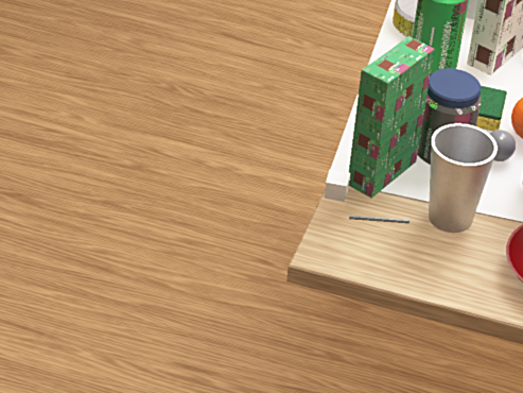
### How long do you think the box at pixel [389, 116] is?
Maybe 0.6 ft.

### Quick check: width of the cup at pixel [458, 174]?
Just about 0.2 ft.

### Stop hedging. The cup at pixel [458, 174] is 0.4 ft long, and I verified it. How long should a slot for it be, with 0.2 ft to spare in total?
It works out to 0.6 ft.

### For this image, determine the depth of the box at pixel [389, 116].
That's 5.6 ft.

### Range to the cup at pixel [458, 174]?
It's 5.5 ft away.

